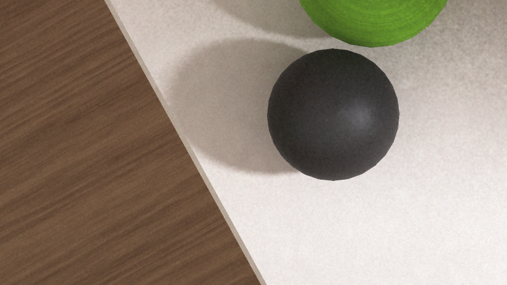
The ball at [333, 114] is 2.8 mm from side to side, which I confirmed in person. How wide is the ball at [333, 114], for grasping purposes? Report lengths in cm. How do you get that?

2.8 mm can't be right, so I'll go by the picture.
Depth ≈ 65.0 cm
Opposite edges: (286, 68), (379, 161)
Size in pixels = sqrt((379 - 286)^2 + (161 - 68)^2) = 132 px
Focal length ≈ 1750 px
True size = depth * size in pixels / focal length = 65.0 * 132 / 1750 = 4.9 cm
